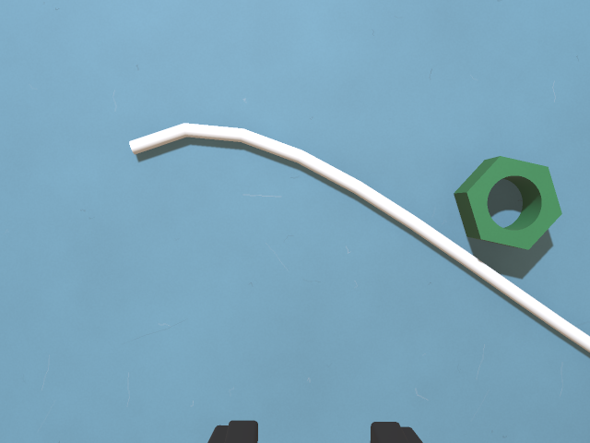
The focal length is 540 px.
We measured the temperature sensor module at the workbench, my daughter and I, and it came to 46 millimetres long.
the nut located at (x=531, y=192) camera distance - 212 millimetres.
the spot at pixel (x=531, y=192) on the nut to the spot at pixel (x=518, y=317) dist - 52 millimetres.
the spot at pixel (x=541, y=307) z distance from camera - 218 millimetres.
